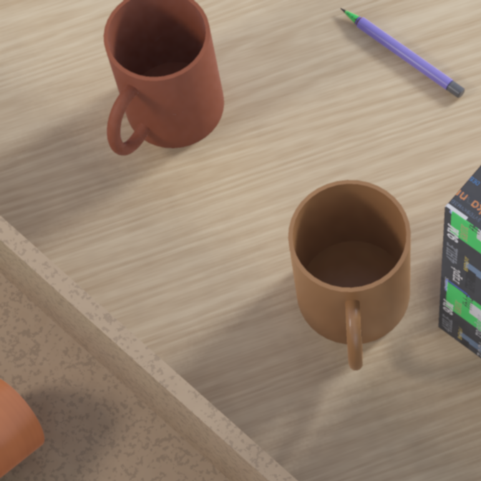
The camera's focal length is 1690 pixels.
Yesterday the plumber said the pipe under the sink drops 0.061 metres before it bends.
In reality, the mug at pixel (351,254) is 0.08 metres wide.
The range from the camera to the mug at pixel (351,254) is 1.25 metres.
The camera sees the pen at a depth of 1.31 metres.
